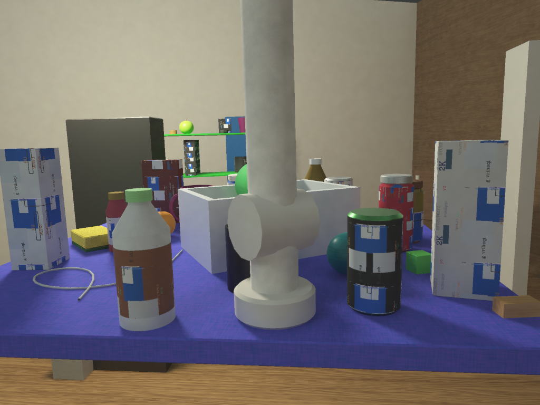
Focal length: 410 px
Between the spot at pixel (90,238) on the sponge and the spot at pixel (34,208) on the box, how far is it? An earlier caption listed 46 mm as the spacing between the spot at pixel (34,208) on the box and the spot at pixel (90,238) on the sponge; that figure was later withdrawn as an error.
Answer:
roughly 146 mm
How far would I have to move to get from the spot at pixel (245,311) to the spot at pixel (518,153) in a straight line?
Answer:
roughly 1830 mm
